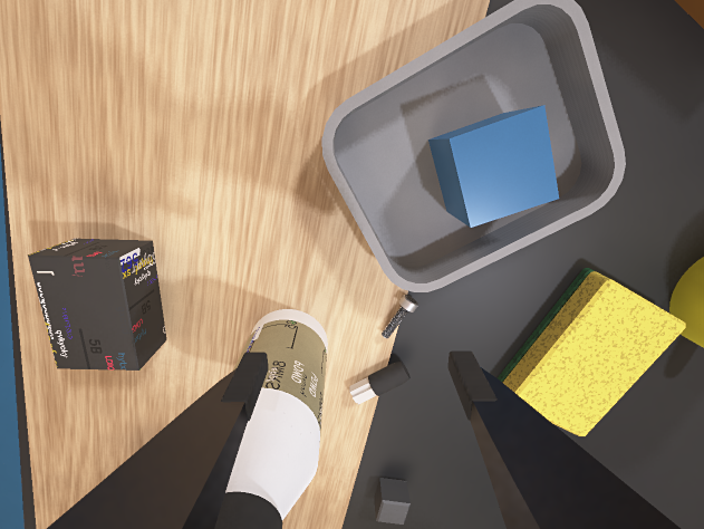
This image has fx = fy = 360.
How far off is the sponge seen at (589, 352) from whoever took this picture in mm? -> I'd say 223 mm.
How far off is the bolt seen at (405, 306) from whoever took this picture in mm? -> 222 mm or so.
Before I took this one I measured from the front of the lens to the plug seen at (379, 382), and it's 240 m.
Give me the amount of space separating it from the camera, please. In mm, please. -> 240 m can't be right. It looks like about 237 mm.
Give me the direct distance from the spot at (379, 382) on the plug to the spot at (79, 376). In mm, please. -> Roughly 205 mm in a straight line.
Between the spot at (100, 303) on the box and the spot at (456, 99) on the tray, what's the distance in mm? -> About 218 mm apart.
